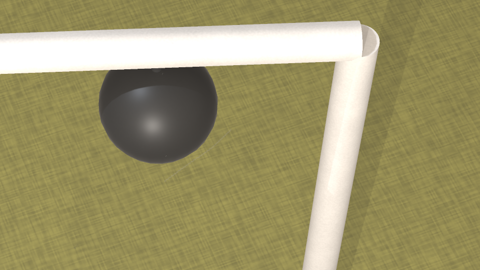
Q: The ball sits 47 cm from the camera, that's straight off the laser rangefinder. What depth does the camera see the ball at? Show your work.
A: Distance from the camera = 47.0 cm, as given
No estimate is needed, so the answer is 47.0 cm.
